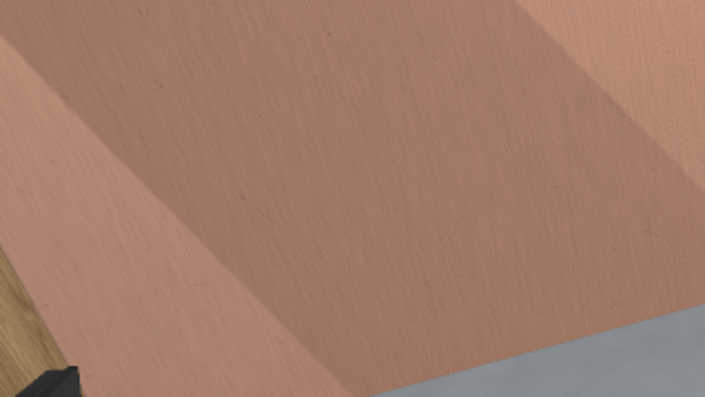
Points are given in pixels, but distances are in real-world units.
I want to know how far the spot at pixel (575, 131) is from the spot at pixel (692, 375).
300 mm
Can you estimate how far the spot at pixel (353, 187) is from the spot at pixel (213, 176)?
69 mm
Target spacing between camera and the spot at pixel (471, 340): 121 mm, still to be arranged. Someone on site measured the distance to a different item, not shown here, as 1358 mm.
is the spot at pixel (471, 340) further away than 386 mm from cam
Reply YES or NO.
YES
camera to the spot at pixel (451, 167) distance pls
428 mm
